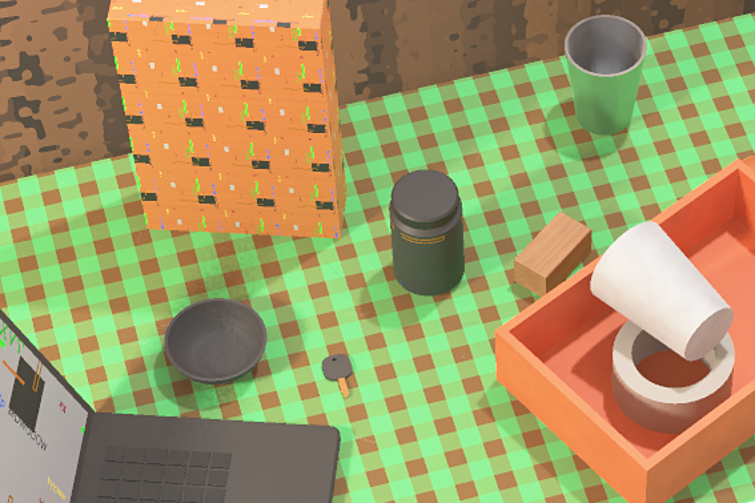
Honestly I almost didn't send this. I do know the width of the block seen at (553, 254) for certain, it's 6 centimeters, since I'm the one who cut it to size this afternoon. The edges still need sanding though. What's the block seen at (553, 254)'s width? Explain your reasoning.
Physical size = 6.0 cm (as stated)
Answer: 6.0 cm
